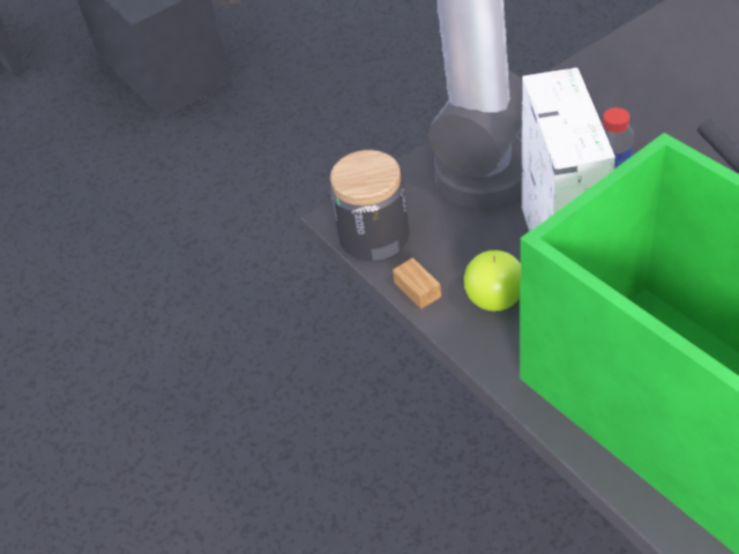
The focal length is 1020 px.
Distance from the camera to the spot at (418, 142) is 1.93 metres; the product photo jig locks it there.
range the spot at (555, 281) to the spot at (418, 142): 1.2 metres.
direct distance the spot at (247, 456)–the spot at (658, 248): 0.81 metres.
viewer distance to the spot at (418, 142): 1.93 metres.
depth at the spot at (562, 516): 1.39 metres.
